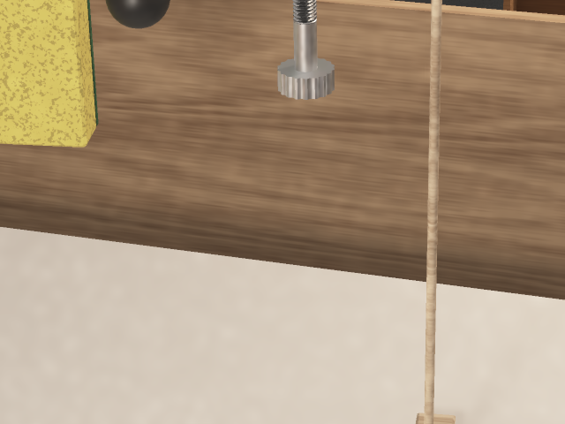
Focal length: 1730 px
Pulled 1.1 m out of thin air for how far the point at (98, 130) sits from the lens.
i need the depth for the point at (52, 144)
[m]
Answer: 1.2
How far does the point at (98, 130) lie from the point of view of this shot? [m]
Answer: 1.86
